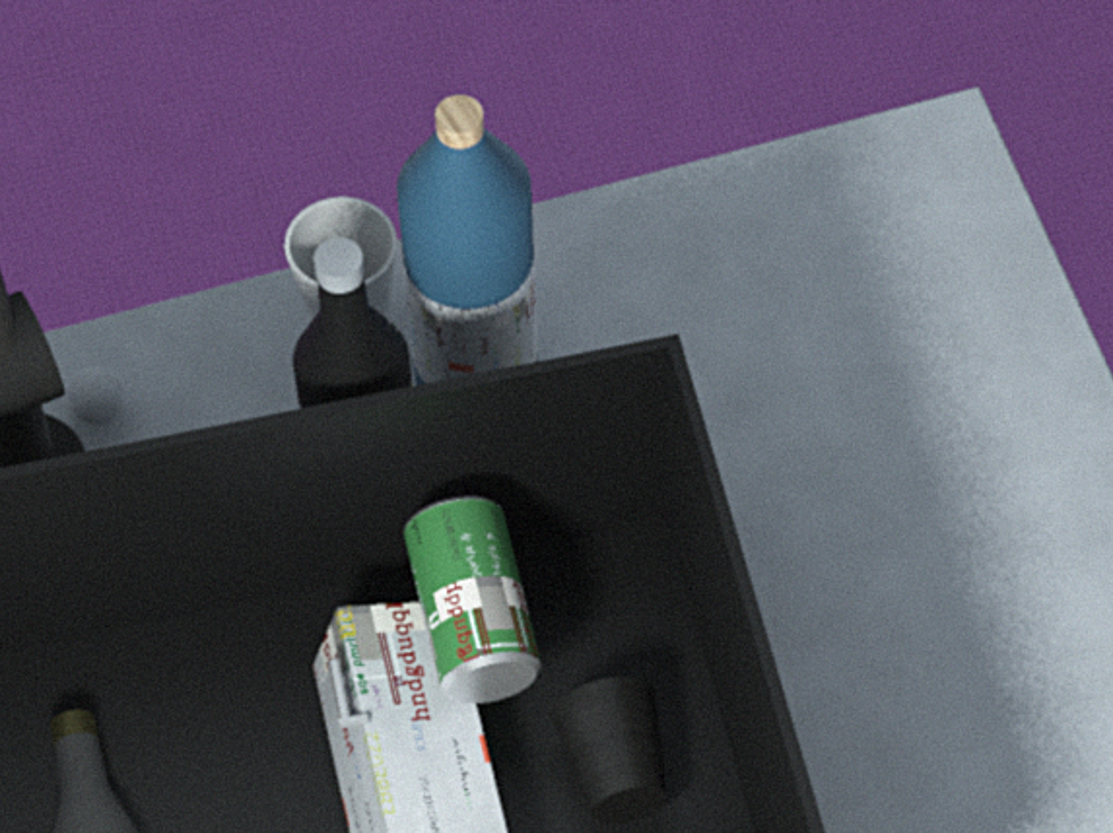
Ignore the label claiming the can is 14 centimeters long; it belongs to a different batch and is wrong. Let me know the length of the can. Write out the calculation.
Depth ≈ 219.5 cm
Opposite edges: (449, 500), (496, 700)
Size in pixels = √((496 - 449)² + (700 - 500)²) = 205 px
Focal length ≈ 3390 px
Real size = depth · size in pixels / focal length = 219.5 · 205 / 3390 = 13.3 cm
